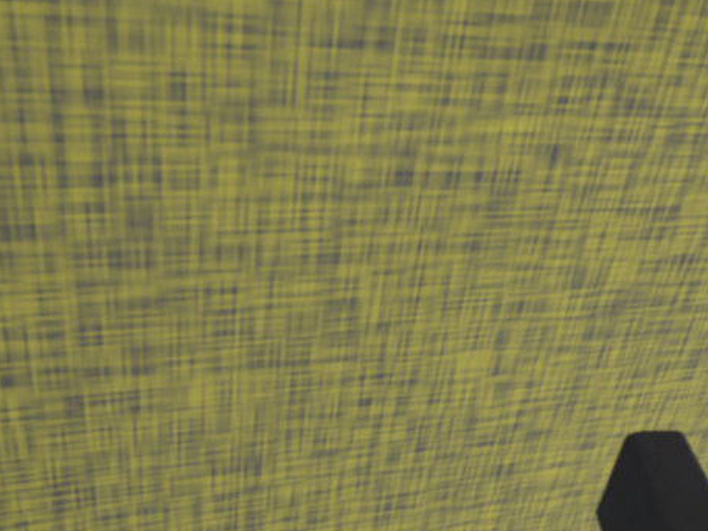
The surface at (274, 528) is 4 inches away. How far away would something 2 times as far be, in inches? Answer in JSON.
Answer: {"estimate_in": 8}
